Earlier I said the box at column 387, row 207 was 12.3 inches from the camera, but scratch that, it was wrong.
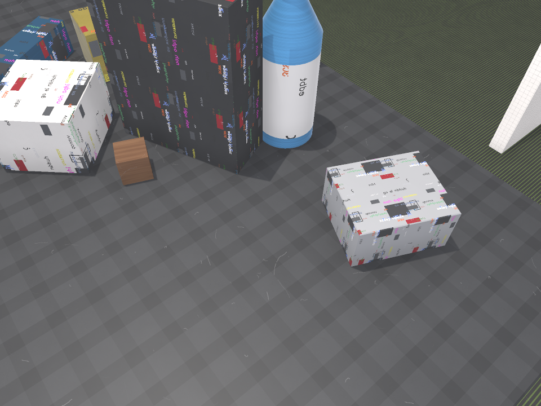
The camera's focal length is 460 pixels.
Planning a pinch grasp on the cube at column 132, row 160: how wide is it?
1.3 inches

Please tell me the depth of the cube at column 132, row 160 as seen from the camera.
18.8 inches

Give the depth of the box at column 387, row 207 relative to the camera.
16.4 inches

